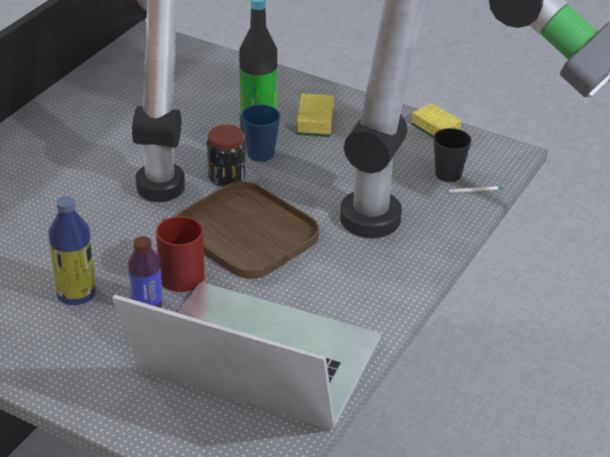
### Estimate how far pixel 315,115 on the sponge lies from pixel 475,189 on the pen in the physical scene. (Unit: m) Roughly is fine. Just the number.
0.4

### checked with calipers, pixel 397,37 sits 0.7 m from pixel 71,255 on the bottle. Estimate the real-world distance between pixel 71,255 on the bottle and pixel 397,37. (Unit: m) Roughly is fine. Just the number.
0.7

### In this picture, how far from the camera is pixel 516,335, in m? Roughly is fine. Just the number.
3.7

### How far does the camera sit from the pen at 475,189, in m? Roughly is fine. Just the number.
2.7

